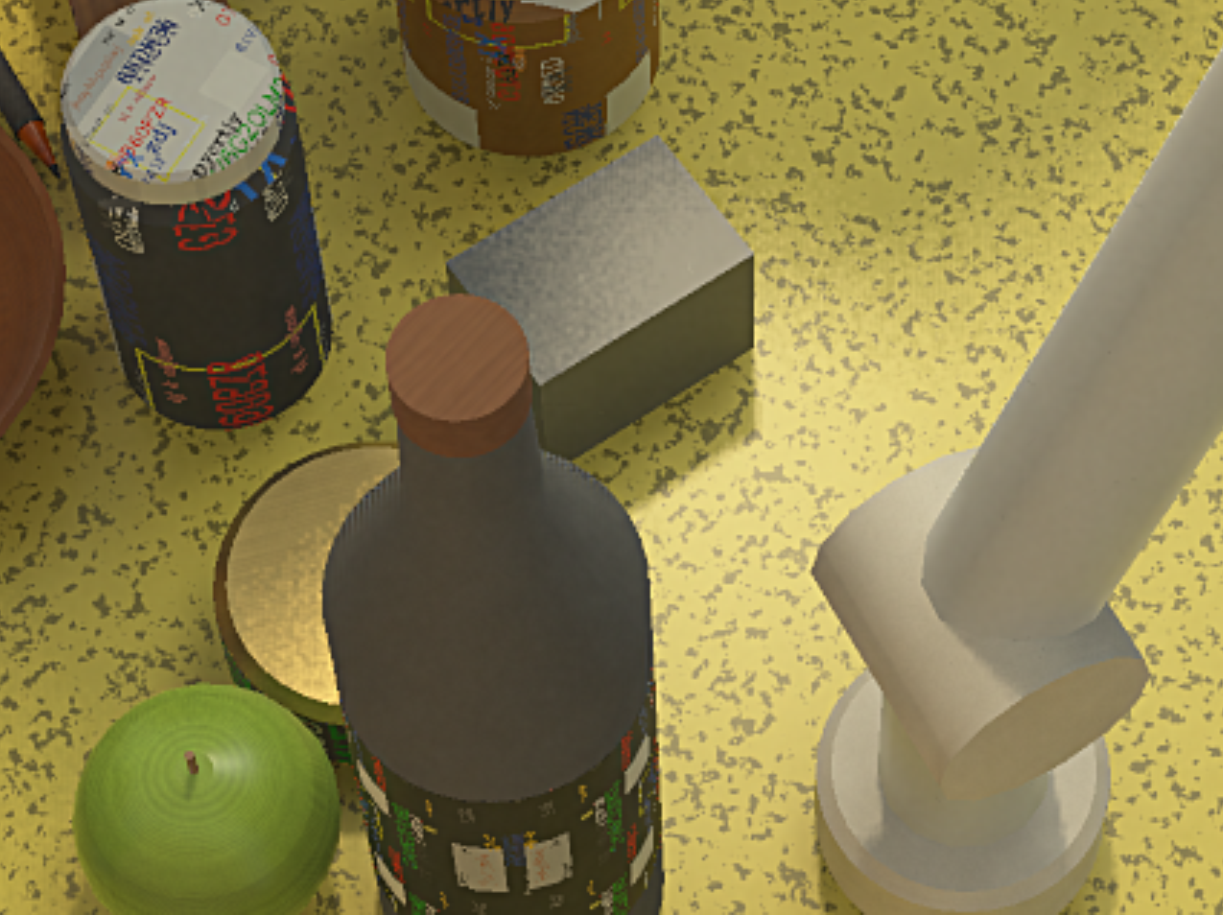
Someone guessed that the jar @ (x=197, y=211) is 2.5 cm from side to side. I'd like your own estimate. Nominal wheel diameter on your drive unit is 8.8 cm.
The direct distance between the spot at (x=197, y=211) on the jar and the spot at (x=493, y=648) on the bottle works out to 20.3 cm.
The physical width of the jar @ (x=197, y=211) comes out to 6 cm.
